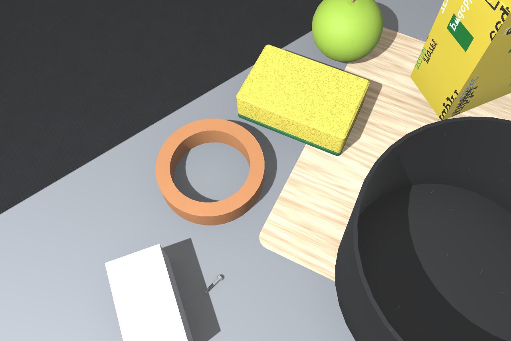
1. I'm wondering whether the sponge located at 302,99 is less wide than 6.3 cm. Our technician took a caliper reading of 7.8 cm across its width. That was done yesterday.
No.
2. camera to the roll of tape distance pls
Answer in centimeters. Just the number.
46.2
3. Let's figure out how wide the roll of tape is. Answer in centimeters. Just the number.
9.9
